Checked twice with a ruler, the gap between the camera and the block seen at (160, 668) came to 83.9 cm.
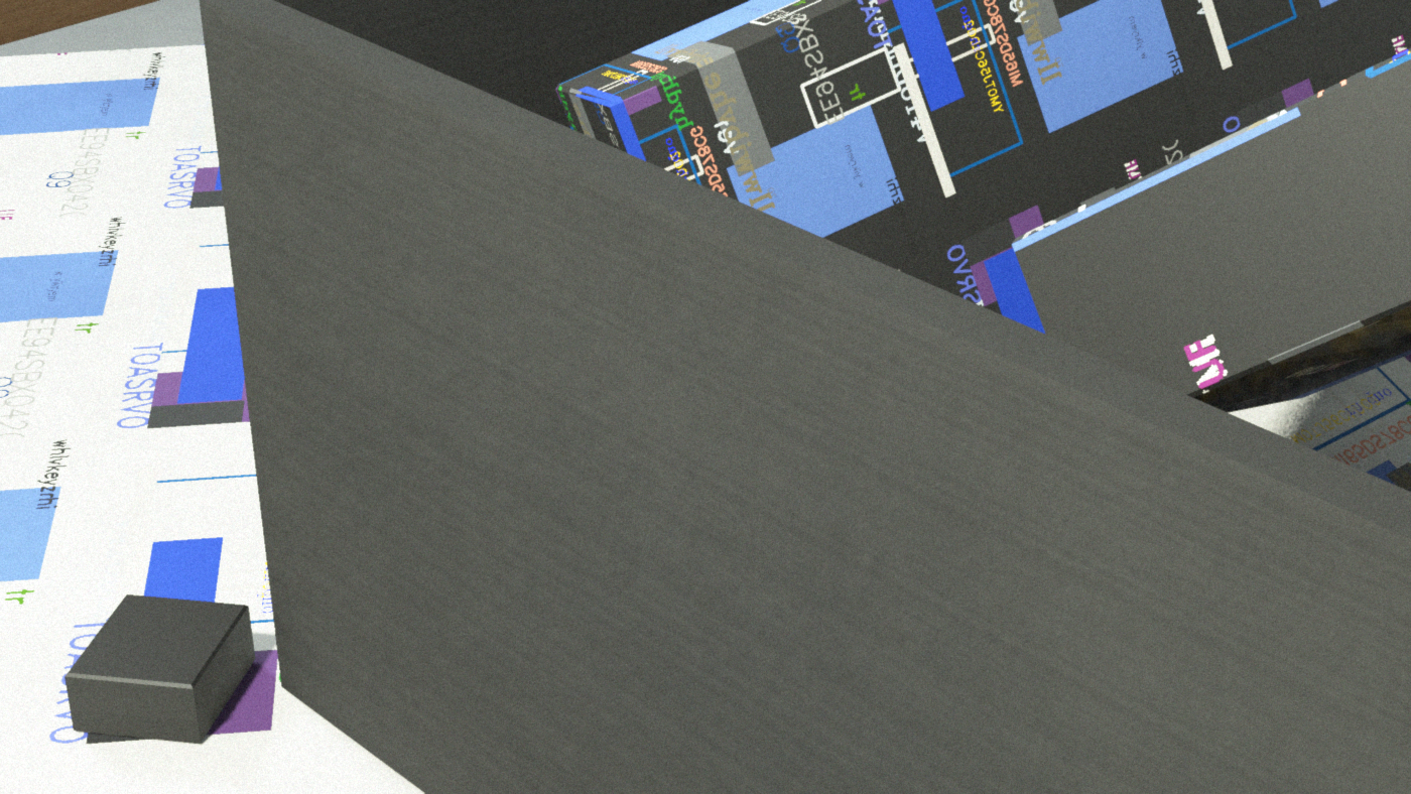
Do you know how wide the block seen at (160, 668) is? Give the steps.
Depth ≈ 83.9 cm (your figure)
Opposite edges: (76, 661), (243, 676)
Size in pixels = √((243 − 76)² + (676 − 661)²) = 168 px
Focal length ≈ 2780 px
True size = depth × size in pixels ÷ focal length = 83.9 × 168 ÷ 2780 = 5.1 cm
